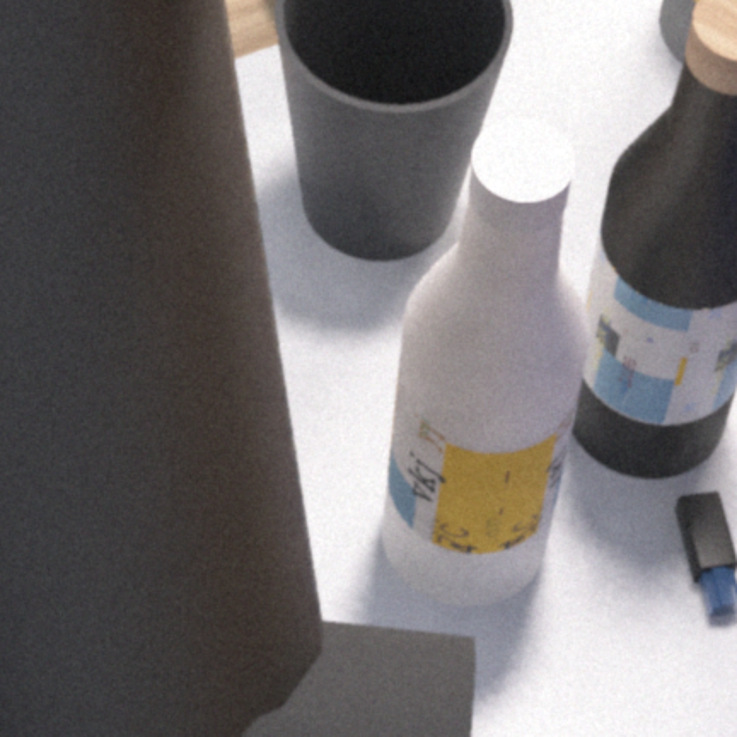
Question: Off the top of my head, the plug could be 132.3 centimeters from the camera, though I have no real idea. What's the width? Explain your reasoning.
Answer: Depth ≈ 103.6 cm
Edge pixels: (689, 560), (735, 547)
Apparent size = √((735 − 689)² + (560 − 547)²) = 48 px
Focal length ≈ 2920 px
Real size = depth × apparent size ÷ focal length = 103.6 × 48 ÷ 2920 = 1.7 cm
